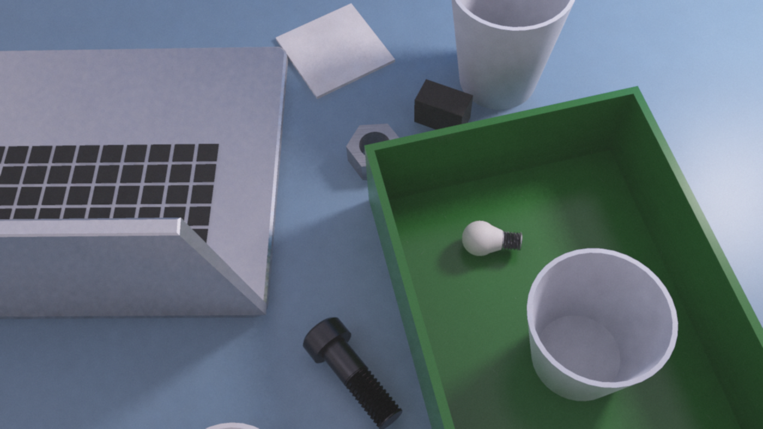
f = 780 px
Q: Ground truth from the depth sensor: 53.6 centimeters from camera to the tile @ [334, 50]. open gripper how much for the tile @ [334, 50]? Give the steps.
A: Depth ≈ 53.6 cm (as stated)
Endpoints: (296, 68), (373, 31)
Size in pixels = sqrt((373 - 296)^2 + (68 - 31)^2) = 85 px
Actual size = depth * size in pixels / focal length = 53.6 * 85 / 780 = 5.8 cm
